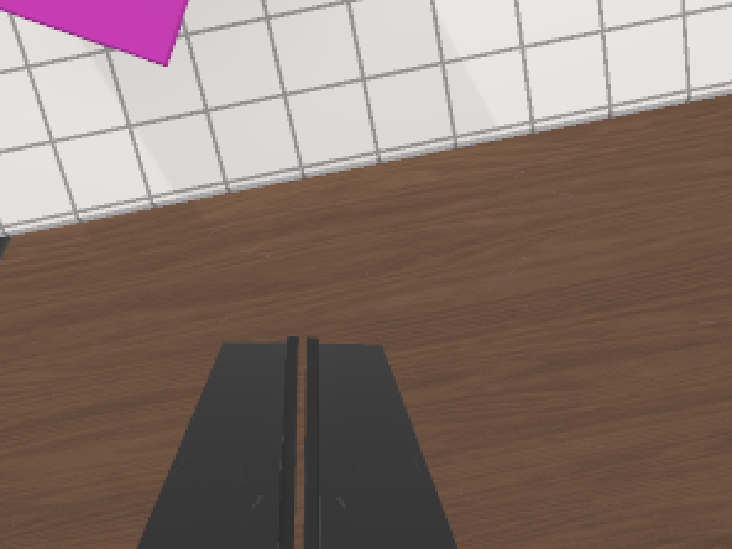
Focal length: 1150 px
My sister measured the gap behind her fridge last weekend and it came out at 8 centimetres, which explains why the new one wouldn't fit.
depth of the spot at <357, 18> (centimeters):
23
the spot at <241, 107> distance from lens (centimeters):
24
